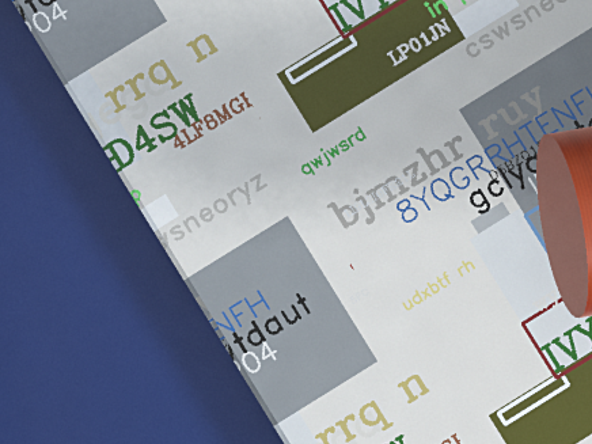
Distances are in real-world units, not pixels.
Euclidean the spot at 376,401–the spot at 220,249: 40 mm
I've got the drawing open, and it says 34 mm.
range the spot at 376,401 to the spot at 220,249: 34 mm
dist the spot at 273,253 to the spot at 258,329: 12 mm
